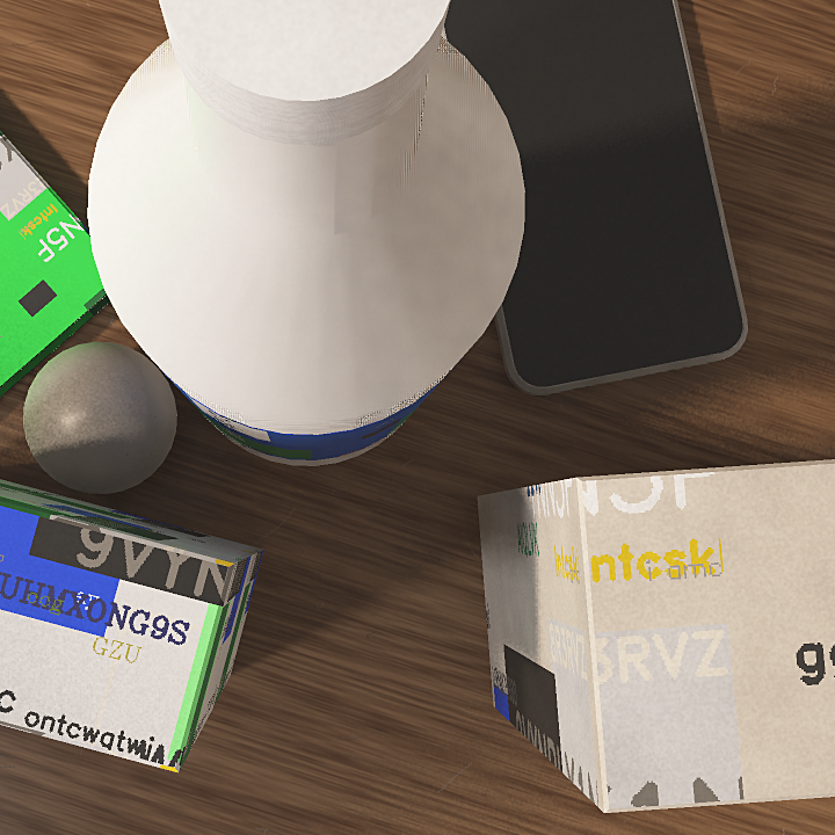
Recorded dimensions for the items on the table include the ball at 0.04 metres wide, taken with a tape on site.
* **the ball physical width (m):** 0.04
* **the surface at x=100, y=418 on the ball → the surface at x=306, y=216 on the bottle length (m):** 0.207
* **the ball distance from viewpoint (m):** 0.388
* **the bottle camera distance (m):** 0.19
